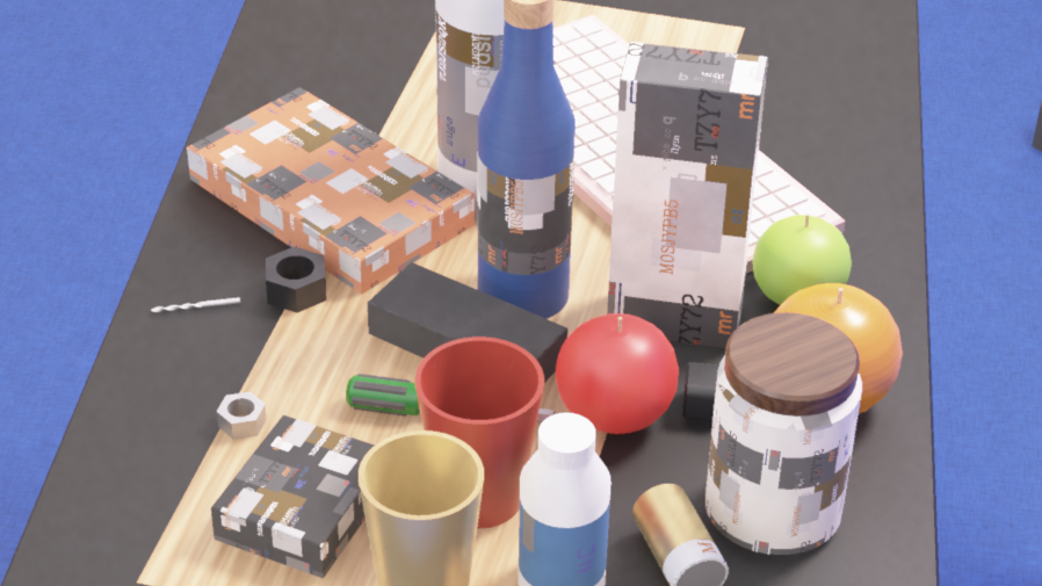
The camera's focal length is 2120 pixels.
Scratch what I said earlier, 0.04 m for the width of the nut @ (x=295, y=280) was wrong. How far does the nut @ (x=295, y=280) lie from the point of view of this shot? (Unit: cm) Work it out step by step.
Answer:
Physical span ≈ 3.8 cm
Opposite edges: (266, 279), (325, 279)
Span in the image = 325 − 266 = 59 px
Distance = focal length × physical span / span in the image = 2120 × 3.8 / 59 = 136.5 cm
